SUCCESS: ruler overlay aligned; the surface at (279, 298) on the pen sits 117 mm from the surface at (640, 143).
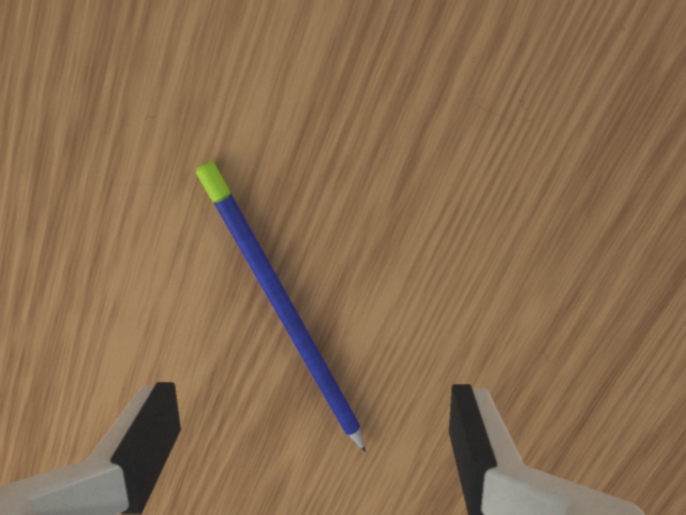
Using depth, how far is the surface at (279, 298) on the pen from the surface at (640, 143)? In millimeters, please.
117 millimetres.
